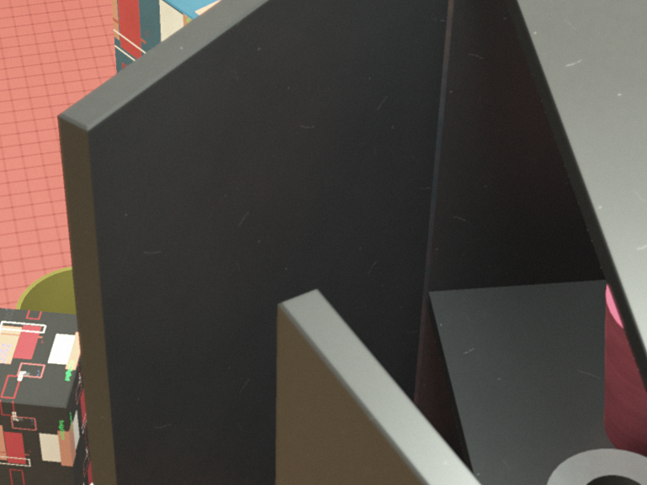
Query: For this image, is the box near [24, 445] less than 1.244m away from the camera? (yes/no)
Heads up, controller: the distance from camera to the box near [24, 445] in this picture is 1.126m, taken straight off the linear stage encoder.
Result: Yes
